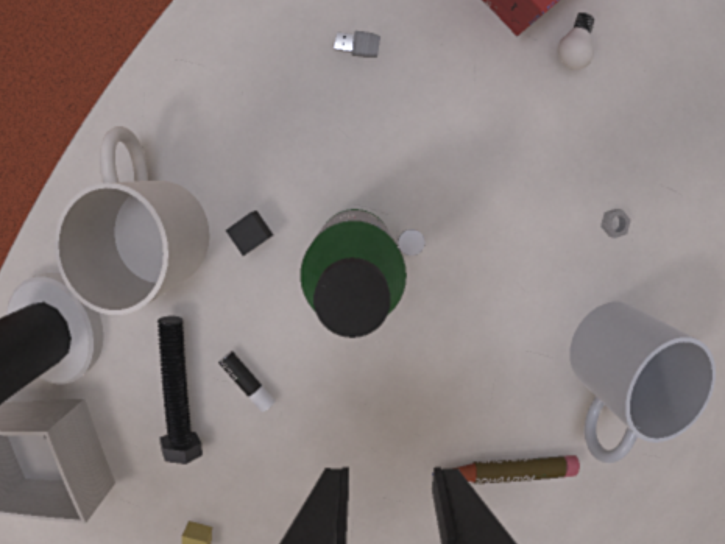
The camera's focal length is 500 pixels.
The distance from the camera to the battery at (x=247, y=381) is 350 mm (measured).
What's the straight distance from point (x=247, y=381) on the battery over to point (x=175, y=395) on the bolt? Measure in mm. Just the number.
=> 56
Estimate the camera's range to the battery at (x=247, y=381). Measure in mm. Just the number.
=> 350
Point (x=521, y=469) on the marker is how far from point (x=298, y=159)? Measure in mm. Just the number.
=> 292
